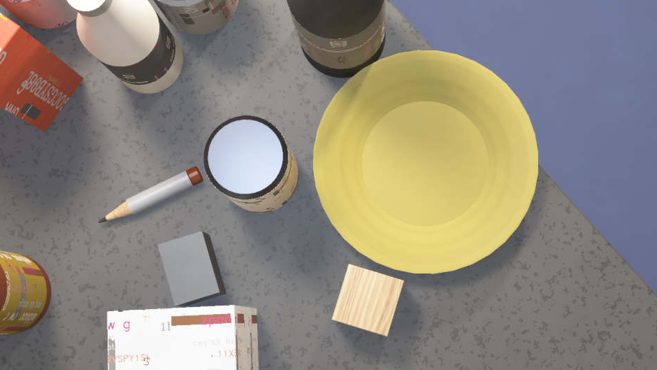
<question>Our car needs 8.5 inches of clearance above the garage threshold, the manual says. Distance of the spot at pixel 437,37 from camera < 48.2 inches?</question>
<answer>no</answer>
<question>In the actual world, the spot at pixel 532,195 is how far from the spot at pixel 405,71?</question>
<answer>6 inches</answer>
